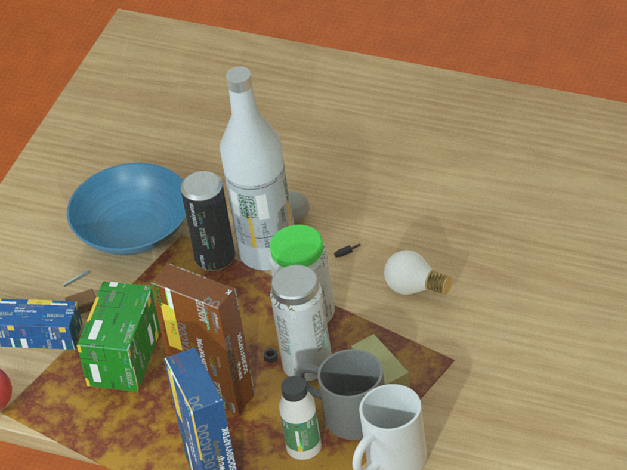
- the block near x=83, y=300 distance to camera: 3.38 m.
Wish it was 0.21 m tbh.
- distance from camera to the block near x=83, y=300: 3.38 m.
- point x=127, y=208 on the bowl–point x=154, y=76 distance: 0.27 m.
